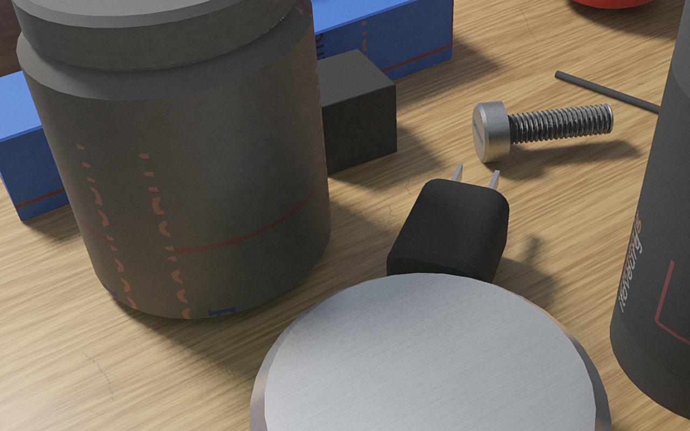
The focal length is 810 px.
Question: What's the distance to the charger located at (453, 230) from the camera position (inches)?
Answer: 9.5 inches

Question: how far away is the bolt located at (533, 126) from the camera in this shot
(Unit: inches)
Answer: 12 inches

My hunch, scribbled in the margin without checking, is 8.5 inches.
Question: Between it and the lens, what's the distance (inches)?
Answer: 12 inches

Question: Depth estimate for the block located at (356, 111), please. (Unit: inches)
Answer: 11.8 inches

